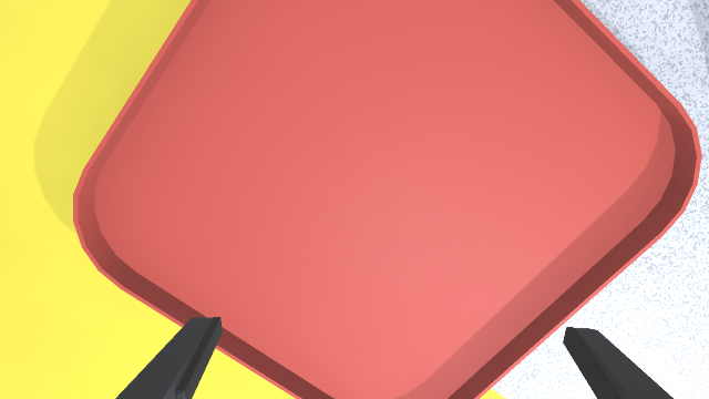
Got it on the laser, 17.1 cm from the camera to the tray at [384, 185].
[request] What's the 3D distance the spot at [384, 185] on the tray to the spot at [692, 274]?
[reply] roughly 13.2 cm
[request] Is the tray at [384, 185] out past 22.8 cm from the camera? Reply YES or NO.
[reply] NO
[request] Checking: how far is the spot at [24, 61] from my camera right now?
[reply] roughly 15.8 cm
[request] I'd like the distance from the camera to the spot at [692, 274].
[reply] roughly 18.6 cm
